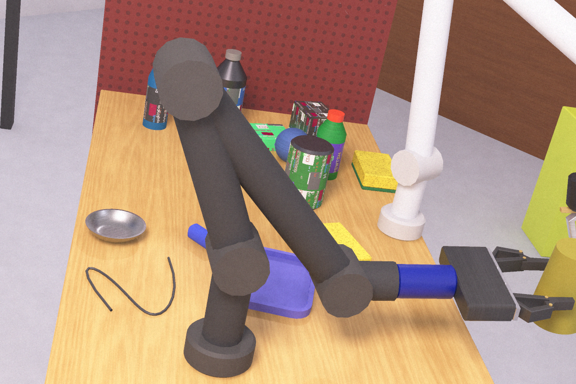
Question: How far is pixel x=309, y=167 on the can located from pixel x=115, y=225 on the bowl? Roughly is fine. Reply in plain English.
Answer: My estimate is 13 inches.

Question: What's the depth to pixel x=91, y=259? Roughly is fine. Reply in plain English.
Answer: The depth is 50 inches.

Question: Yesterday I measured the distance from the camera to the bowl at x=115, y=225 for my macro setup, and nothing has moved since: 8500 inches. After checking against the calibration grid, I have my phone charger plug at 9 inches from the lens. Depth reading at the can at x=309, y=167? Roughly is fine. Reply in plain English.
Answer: Depth: 58 inches.

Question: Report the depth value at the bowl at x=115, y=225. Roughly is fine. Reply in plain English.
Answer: Roughly 53 inches. The 8500 inches figure must have the wrong number or unit.

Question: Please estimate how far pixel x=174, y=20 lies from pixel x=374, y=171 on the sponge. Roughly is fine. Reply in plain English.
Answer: Looks like 21 inches.

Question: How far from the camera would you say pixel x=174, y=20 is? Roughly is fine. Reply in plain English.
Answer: The depth is 72 inches.

